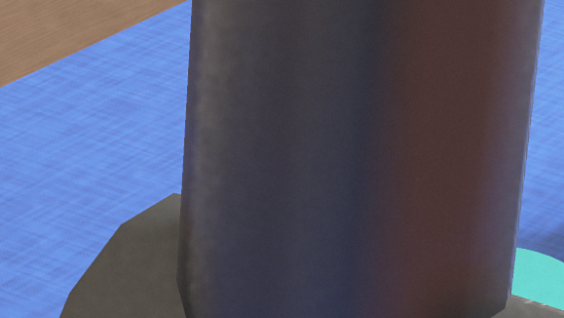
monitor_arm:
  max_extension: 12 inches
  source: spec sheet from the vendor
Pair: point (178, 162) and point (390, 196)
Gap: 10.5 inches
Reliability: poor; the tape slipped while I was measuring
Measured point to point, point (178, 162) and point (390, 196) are 18.3 inches apart.
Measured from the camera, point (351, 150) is 19.5 inches away.
